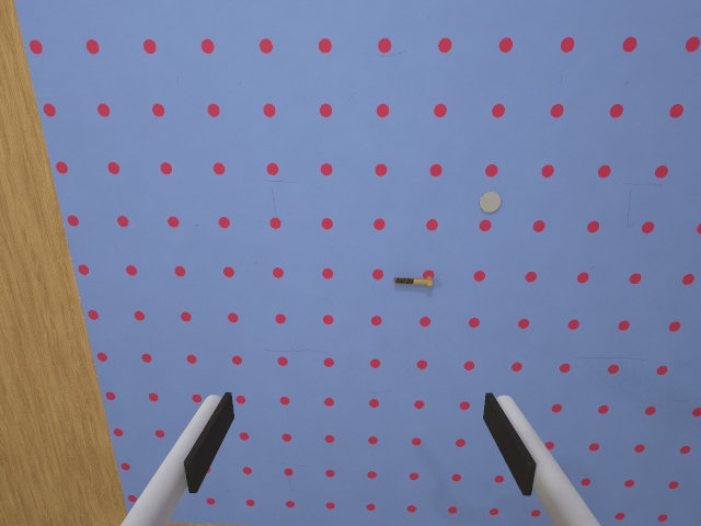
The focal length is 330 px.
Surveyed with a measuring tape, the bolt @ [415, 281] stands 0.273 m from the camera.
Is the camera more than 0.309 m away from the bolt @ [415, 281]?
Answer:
No.
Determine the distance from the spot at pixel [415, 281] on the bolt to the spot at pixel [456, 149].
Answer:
0.107 m.
